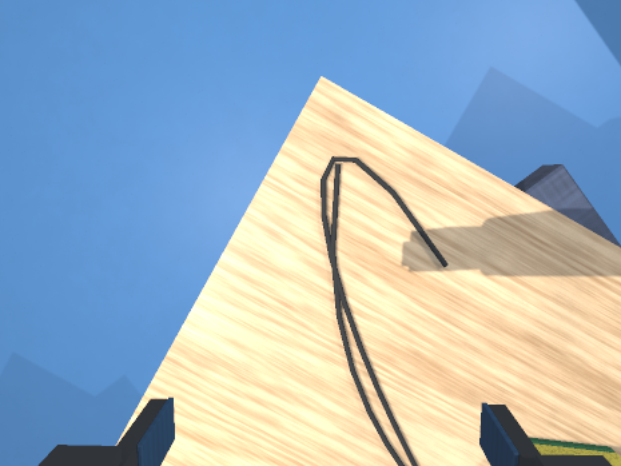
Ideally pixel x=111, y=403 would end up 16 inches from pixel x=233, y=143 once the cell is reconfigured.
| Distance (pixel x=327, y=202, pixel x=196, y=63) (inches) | 35 |
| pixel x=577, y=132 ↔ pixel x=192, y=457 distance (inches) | 44 |
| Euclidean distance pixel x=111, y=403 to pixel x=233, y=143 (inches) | 30 |
